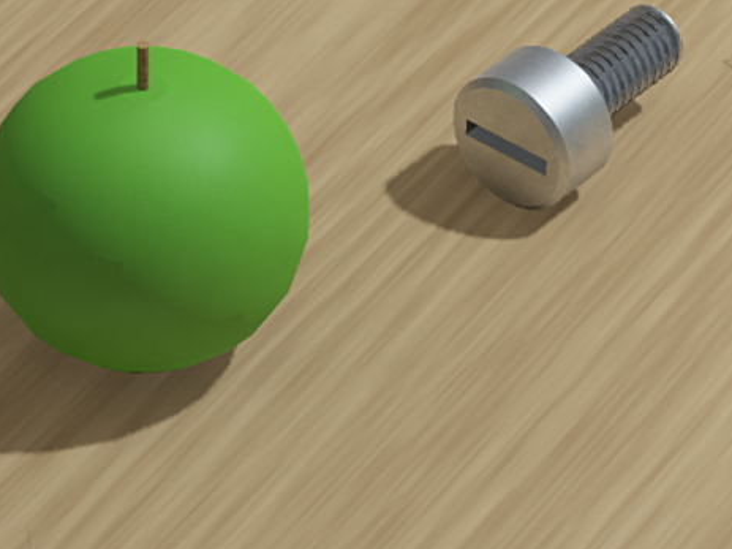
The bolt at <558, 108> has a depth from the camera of 100.8 cm.
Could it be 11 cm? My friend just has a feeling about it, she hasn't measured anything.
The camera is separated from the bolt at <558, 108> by 100.8 cm.
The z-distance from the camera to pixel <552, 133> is 100.7 cm.
